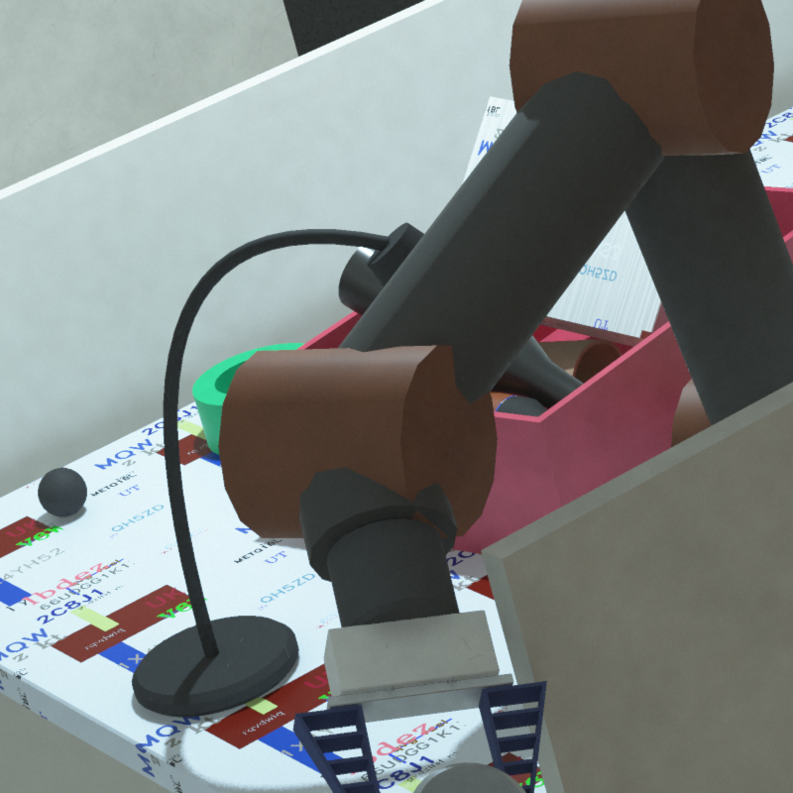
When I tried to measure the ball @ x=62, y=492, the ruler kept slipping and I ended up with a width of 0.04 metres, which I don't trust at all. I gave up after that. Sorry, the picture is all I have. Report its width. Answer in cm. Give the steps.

Distance ≈ 292.1 cm
Opposite edges: (38, 492), (86, 492)
Span in the image = 86 − 38 = 48 px
Focal length ≈ 3640 px
Physical span = distance × span in the image ÷ focal length = 292.1 × 48 ÷ 3640 = 3.9 cm
